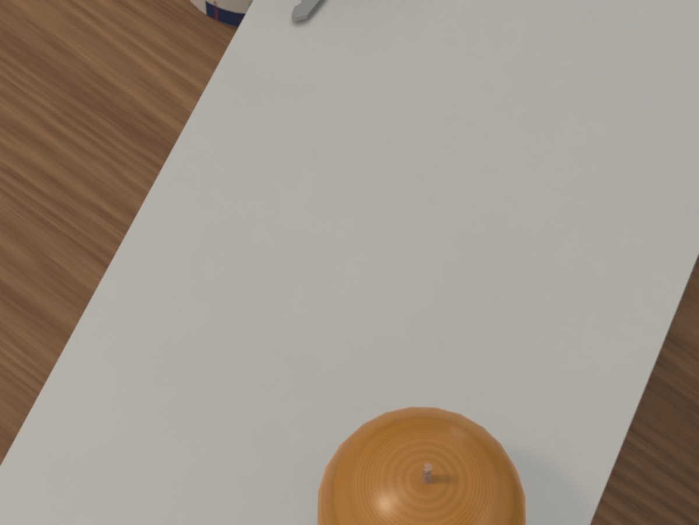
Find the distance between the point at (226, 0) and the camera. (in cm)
91.3 centimeters
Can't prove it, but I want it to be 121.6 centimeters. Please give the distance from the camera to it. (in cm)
91.3 centimeters
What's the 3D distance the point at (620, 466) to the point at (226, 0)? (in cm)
27.2 centimeters
